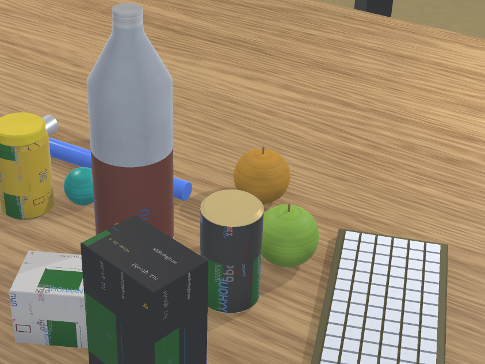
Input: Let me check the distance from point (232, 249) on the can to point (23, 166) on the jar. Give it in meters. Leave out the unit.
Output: 0.298
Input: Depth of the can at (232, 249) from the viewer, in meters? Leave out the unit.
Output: 0.918
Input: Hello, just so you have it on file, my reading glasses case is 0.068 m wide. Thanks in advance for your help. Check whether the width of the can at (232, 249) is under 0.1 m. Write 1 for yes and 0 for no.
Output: 1
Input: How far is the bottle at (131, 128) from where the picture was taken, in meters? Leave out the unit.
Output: 0.902
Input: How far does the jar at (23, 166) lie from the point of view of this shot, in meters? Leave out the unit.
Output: 1.064
